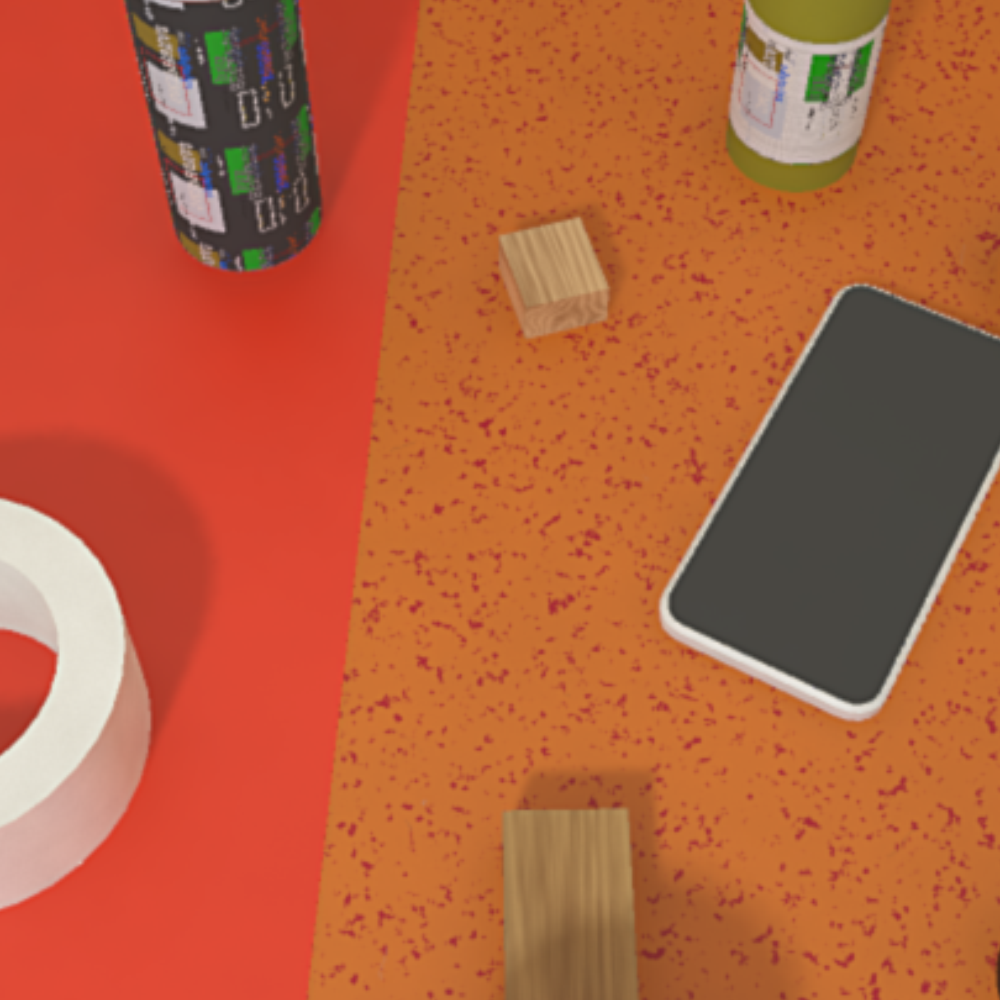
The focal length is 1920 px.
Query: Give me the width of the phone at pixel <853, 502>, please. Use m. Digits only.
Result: 0.073
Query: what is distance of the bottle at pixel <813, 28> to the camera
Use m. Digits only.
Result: 0.626
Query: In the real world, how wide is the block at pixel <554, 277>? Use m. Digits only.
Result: 0.032
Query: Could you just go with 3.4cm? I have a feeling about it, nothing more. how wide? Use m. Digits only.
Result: 0.032
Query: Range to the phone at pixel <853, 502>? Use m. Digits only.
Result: 0.61
